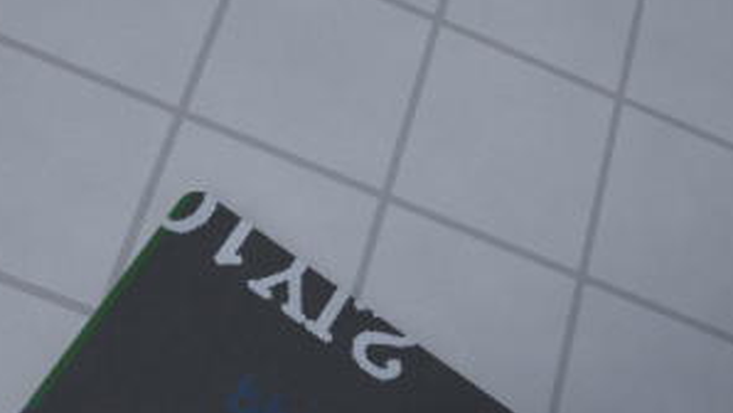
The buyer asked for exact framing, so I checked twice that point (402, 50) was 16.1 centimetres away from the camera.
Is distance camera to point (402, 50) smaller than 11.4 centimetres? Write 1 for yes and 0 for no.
0
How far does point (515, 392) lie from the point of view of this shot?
Depth: 14.9 centimetres.
